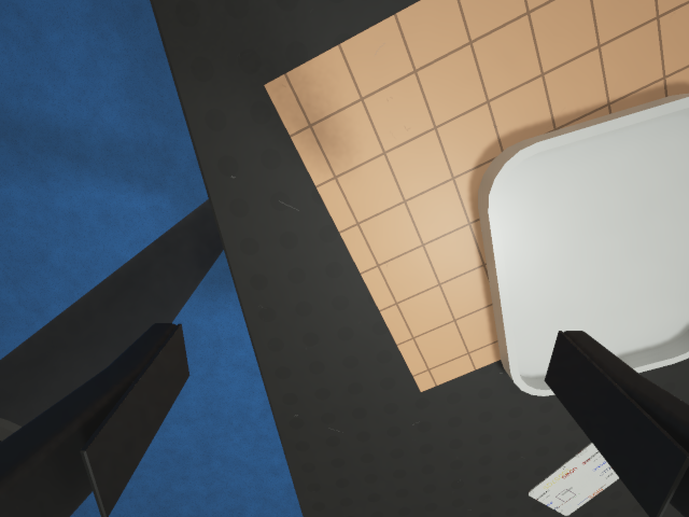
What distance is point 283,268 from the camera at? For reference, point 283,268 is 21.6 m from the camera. That 21.6 m doesn't fit this picture. I'd estimate 21.6 cm.
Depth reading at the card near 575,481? It's about 30.4 cm away.
